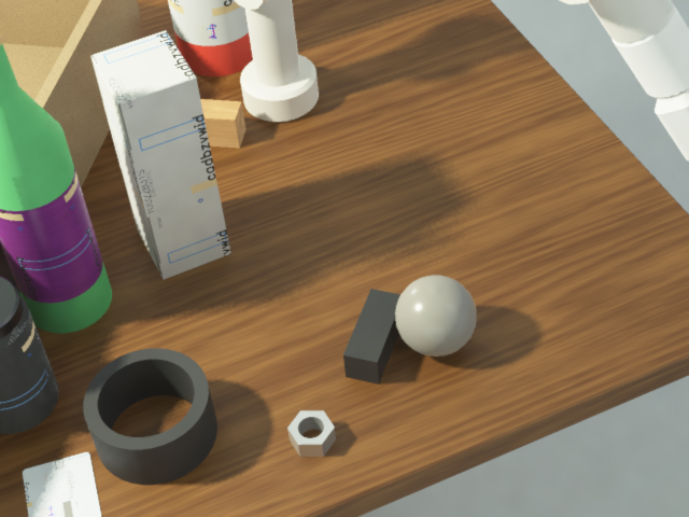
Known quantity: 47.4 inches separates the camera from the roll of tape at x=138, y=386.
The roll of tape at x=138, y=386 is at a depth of 47.4 inches.
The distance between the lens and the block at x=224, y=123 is 56.2 inches.
